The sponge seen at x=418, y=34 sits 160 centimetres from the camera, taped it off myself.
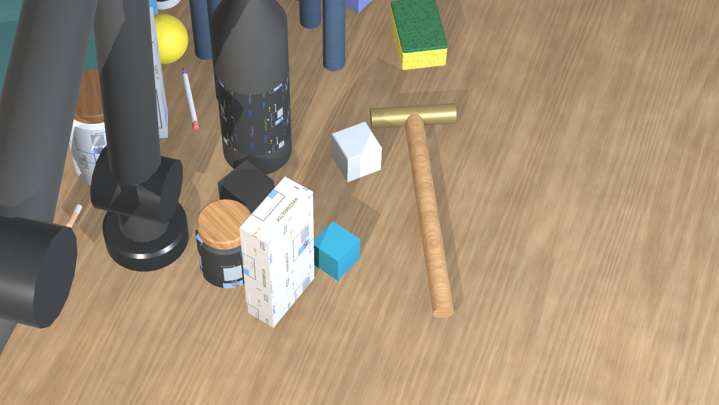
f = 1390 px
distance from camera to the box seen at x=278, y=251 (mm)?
1313
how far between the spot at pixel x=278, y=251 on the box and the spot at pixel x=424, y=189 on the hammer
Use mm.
230
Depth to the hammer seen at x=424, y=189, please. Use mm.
1481
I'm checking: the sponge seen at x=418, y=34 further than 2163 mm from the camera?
Nope.
